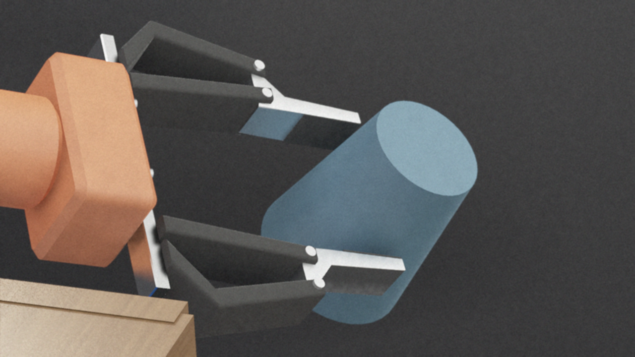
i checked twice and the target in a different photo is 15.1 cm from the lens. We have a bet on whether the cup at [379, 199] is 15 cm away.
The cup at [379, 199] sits 84.3 cm from the camera.
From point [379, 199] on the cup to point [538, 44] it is 31 cm.
